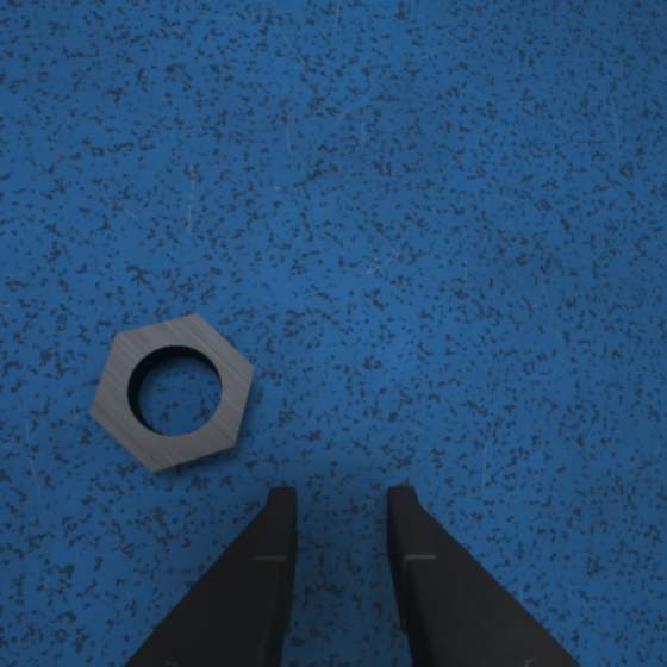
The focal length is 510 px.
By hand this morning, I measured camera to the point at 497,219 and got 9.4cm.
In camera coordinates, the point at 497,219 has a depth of 9.4cm.
